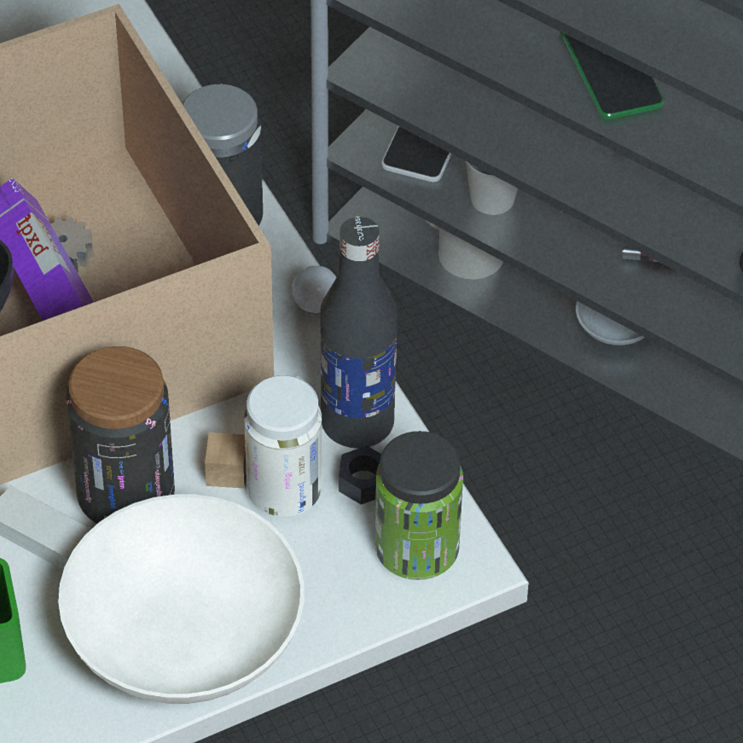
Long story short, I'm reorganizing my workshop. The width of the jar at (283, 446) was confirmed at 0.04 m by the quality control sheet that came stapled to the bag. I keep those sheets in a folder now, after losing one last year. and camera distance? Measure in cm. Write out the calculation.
Actual span ≈ 4.0 cm, as given
Opposite edges: (245, 445), (321, 445)
Span in the image = 321 - 245 = 76 px
Focal length ≈ 2990 px
Depth = focal length · actual span / span in the image = 2990 · 4.0 / 76 = 157.4 cm
